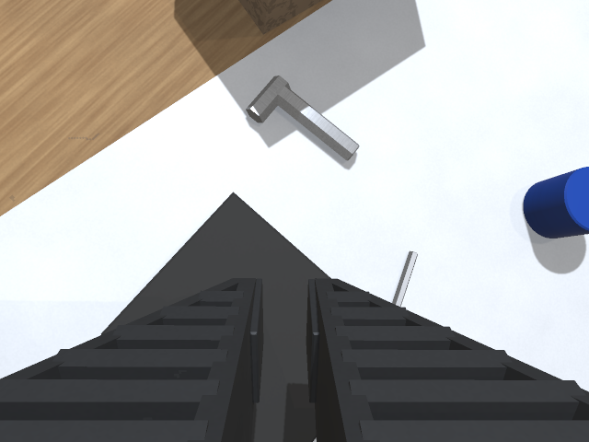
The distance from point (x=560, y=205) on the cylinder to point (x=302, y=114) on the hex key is 9.4 cm.
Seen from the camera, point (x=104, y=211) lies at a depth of 14.6 cm.
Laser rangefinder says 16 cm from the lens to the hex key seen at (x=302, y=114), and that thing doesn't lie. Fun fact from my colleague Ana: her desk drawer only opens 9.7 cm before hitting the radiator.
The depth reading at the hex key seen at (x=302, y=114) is 16 cm.
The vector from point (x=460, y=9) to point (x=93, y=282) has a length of 18 cm.
